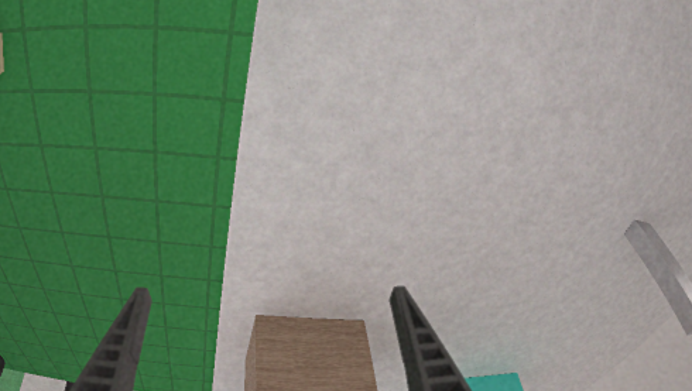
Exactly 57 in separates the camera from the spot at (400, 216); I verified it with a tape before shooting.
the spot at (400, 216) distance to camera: 57 in.
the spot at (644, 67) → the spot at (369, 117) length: 45 in.
